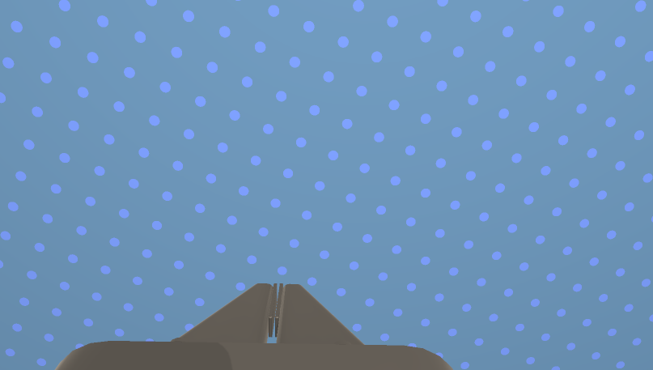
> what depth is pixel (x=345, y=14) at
23.4 cm
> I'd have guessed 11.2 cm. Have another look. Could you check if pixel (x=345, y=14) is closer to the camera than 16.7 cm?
no
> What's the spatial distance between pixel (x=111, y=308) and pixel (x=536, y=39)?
25.9 cm
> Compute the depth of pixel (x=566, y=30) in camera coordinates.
23.9 cm
